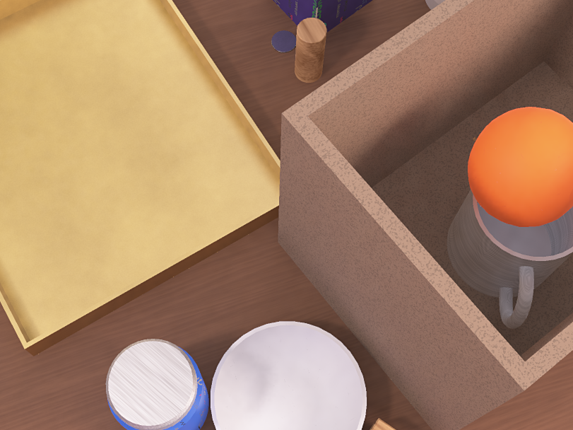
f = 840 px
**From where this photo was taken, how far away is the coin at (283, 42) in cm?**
75.5 cm.

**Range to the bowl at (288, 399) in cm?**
63.7 cm.

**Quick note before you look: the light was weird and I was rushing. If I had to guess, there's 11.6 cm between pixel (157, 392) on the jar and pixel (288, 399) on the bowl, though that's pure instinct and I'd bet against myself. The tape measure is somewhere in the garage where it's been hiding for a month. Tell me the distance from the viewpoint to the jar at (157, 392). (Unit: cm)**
54.8 cm.

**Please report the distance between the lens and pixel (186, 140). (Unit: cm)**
71.7 cm.

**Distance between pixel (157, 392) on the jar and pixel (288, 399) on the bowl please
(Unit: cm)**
12.7 cm.

